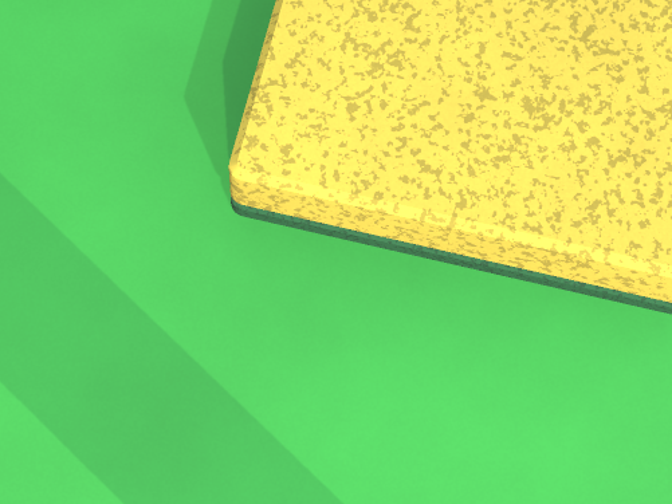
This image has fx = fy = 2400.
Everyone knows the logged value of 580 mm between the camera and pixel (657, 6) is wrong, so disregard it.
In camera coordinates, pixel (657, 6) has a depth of 577 mm.
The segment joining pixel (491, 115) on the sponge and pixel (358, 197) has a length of 38 mm.
